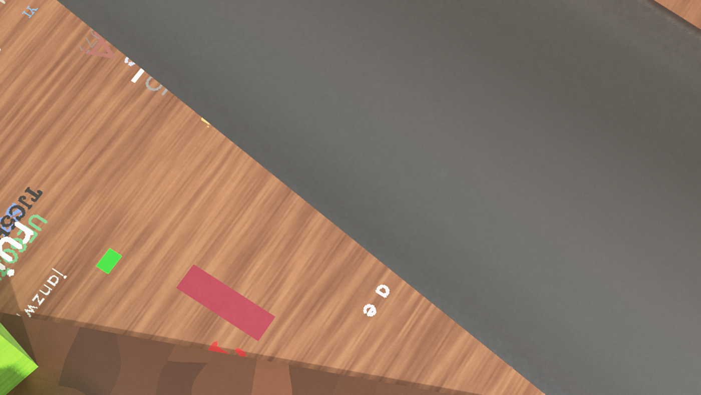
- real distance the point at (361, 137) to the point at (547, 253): 40 millimeters
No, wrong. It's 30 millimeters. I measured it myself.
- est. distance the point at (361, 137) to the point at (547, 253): 30 millimeters
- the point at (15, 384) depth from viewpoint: 379 millimeters
